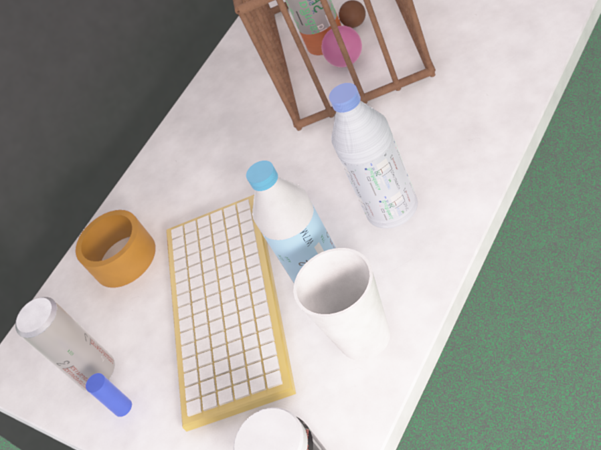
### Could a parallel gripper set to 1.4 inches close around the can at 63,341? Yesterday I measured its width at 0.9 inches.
yes

